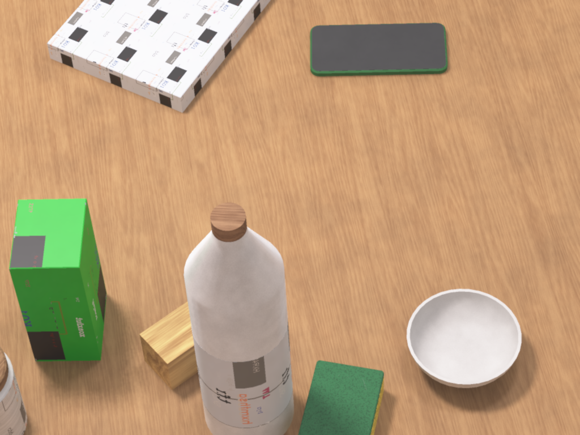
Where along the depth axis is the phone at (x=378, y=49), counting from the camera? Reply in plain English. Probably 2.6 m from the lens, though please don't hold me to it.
It's 1.97 m away.
